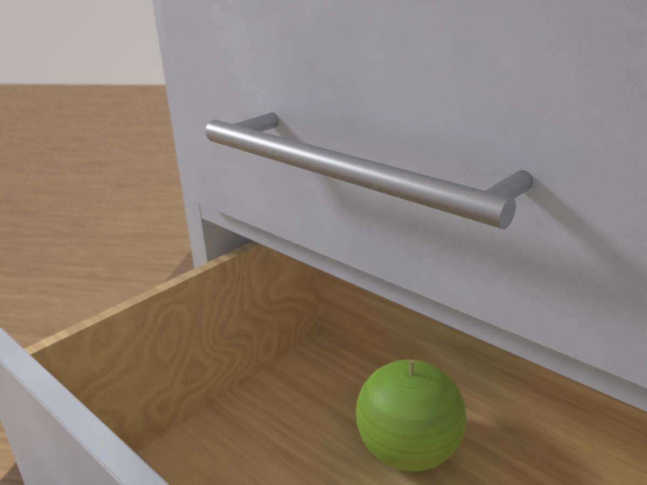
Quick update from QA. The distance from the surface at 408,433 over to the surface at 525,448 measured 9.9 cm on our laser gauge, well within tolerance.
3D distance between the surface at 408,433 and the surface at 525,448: 9.9 cm
